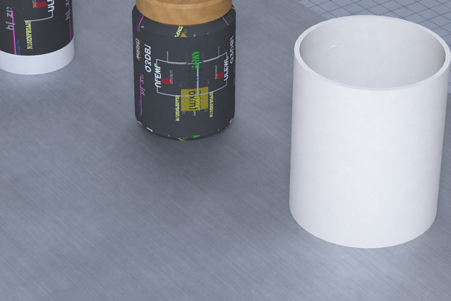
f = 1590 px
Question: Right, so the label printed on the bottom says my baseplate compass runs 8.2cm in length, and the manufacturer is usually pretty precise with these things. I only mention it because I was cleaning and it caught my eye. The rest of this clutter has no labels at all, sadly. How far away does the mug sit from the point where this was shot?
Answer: 89.3cm

